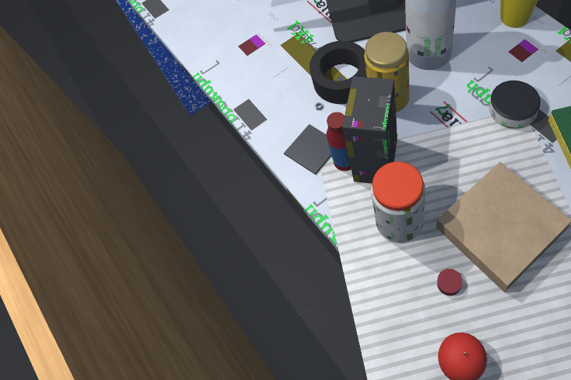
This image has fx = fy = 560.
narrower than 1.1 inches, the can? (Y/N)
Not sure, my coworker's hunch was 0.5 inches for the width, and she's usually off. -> N
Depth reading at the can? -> 38.1 inches
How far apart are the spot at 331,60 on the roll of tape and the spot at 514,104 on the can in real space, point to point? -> 13.9 inches
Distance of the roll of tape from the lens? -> 42.3 inches
